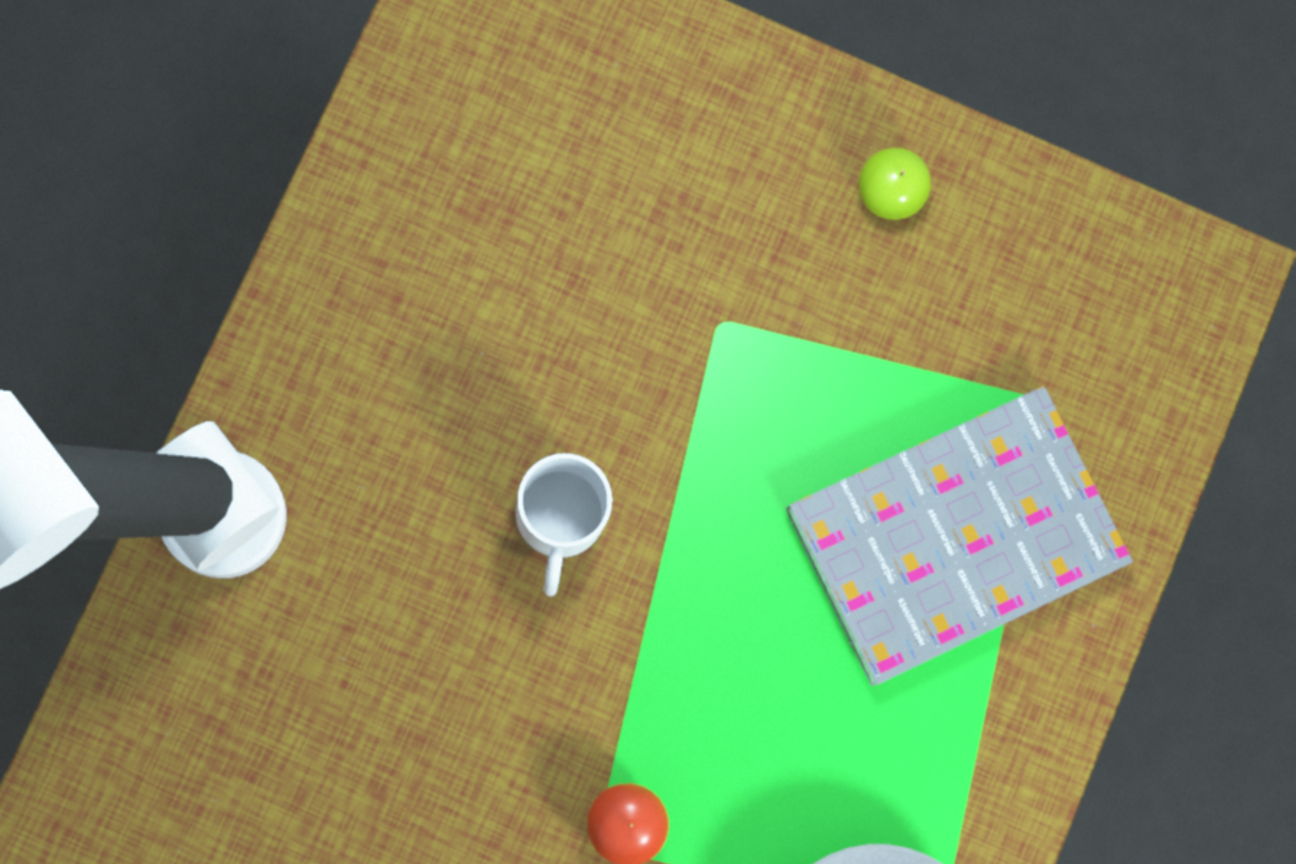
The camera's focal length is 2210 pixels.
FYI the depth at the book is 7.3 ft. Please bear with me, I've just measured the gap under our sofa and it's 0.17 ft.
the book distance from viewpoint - 7.3 ft
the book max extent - 1 ft
